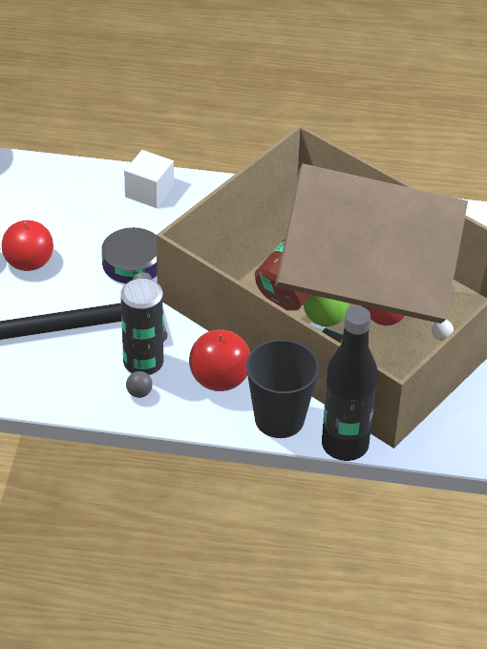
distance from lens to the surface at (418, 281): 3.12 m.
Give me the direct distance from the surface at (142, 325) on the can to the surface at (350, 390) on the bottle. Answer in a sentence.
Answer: It comes to 0.4 m.
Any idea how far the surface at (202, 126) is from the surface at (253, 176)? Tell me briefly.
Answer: 1.8 m
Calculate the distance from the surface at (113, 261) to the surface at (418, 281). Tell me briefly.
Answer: 0.59 m
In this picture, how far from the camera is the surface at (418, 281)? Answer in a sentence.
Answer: It's 3.12 m.
